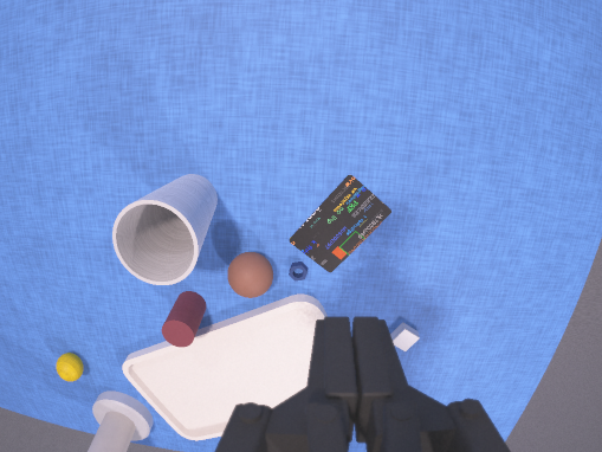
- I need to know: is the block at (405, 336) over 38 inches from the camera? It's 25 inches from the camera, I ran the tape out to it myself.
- No
